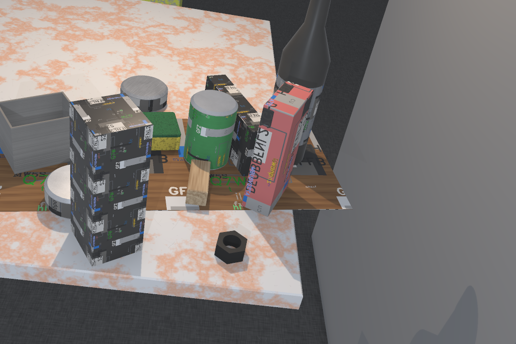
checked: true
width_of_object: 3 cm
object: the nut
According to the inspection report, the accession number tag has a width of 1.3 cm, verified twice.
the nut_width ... 3 cm
